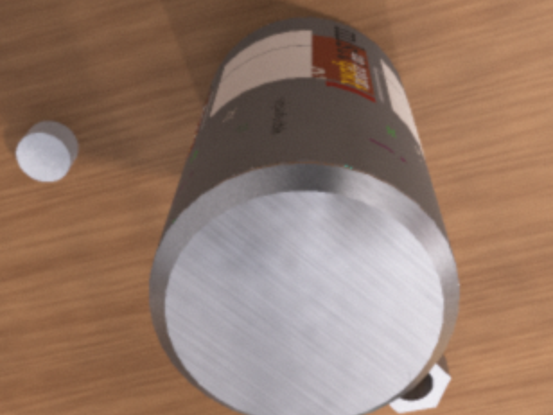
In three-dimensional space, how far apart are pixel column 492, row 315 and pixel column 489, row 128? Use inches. 3 inches.
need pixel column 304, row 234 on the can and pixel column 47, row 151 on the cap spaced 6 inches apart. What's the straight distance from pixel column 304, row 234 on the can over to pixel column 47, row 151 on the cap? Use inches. 5.6 inches.
